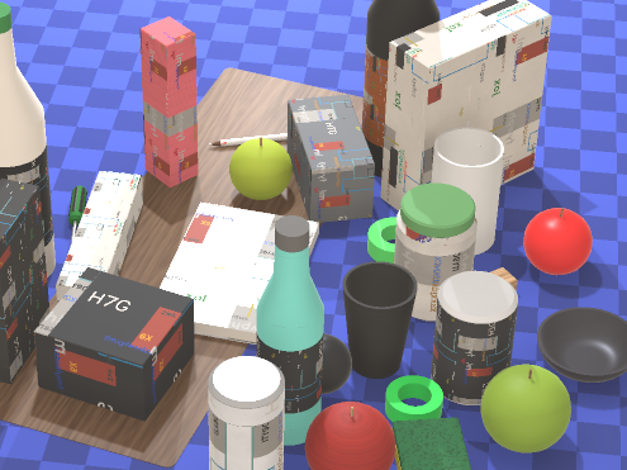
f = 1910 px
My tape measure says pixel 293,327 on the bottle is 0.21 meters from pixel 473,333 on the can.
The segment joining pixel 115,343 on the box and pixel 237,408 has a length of 0.21 meters.
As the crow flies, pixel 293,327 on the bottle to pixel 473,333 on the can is 0.21 meters.
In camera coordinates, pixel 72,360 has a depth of 2.06 meters.
